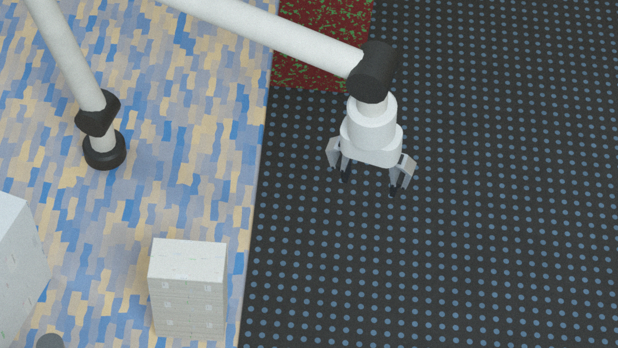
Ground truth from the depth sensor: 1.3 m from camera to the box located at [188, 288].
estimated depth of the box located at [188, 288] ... 1.3 m.
